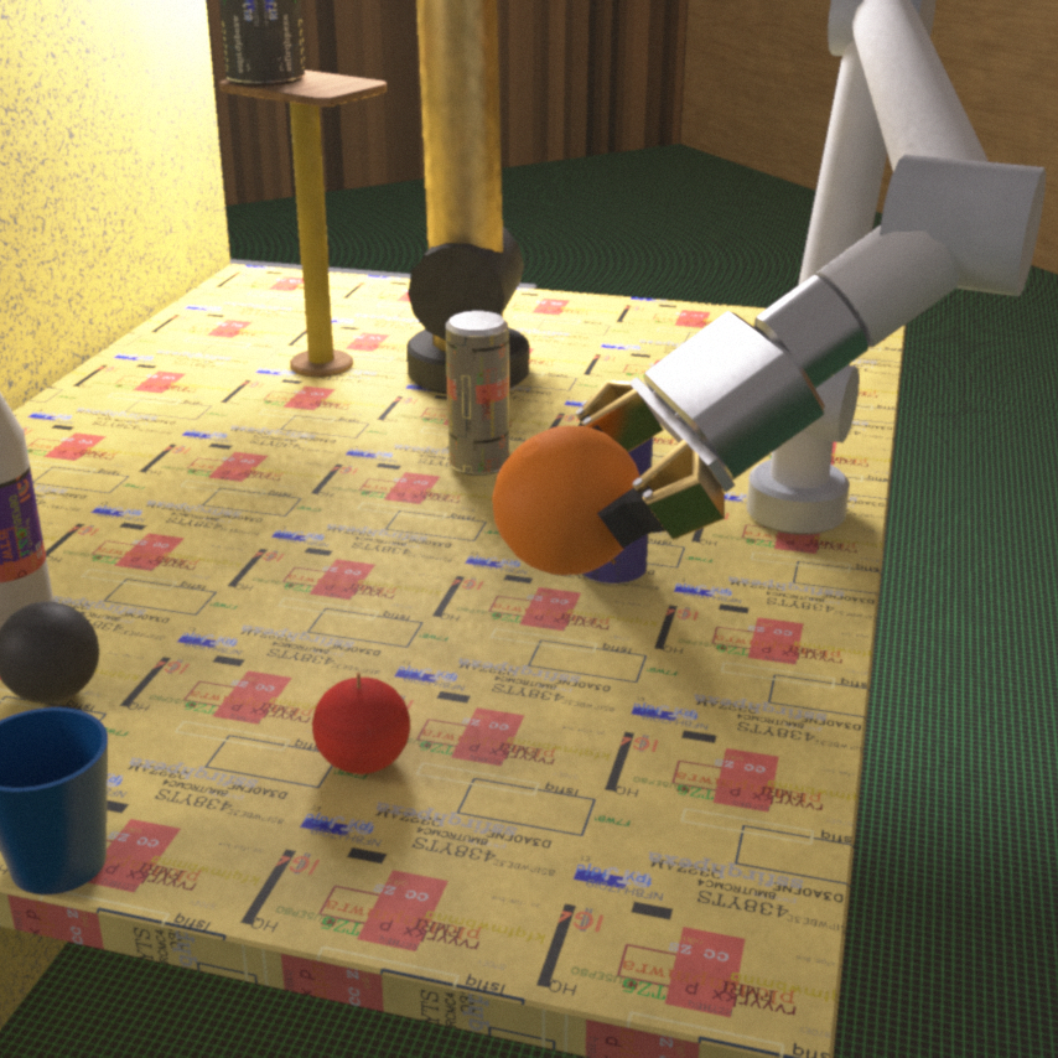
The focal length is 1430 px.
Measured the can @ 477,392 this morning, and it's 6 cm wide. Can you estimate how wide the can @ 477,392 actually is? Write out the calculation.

Real span ≈ 6.0 cm (as stated)
No estimate is needed, so the answer is 6.0 cm.
